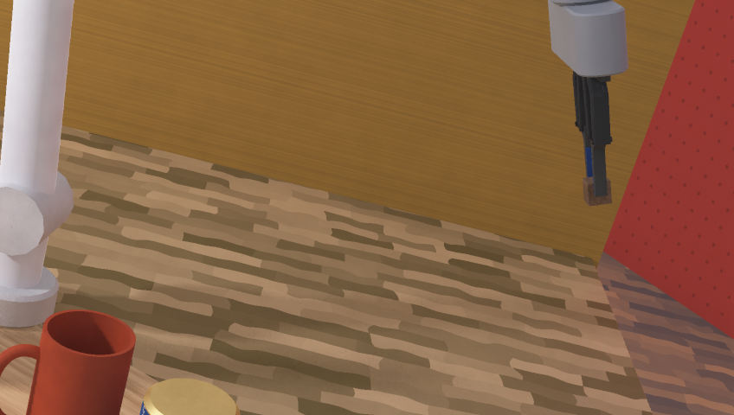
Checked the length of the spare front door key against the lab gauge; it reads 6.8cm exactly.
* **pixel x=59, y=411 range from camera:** 100cm
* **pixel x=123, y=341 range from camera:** 104cm
